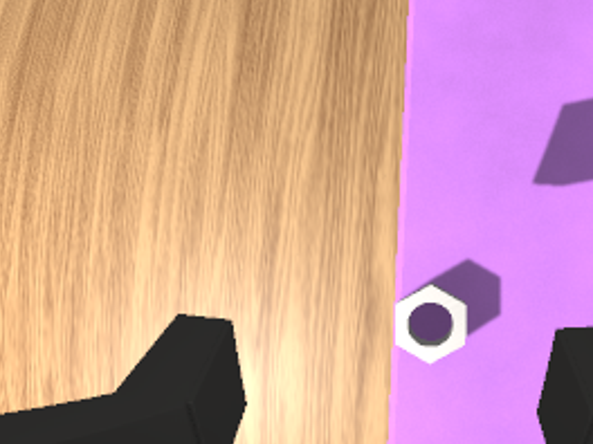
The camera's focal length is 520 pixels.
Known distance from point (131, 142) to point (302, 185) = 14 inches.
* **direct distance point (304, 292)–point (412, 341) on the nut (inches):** 28
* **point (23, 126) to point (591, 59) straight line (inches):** 46
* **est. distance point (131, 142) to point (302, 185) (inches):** 14
